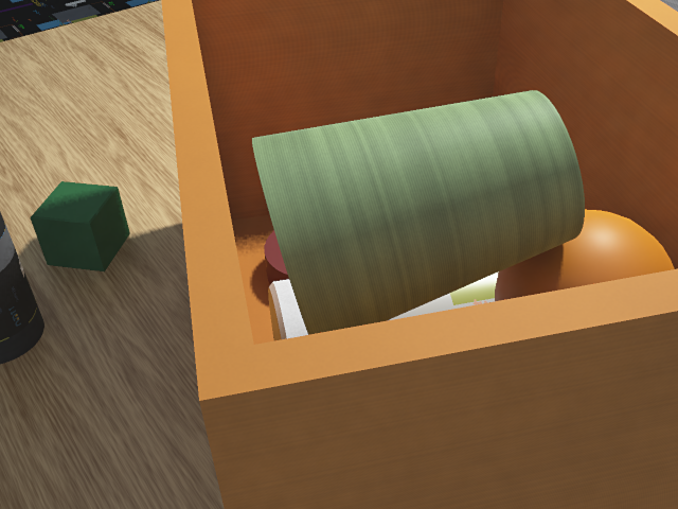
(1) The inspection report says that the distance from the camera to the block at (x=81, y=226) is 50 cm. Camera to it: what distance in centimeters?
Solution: 50 cm
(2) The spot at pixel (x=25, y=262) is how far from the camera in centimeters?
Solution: ~54 cm
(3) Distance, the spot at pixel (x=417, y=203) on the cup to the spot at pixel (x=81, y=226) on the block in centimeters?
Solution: ~33 cm
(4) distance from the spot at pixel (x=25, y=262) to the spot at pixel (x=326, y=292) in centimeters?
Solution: ~37 cm
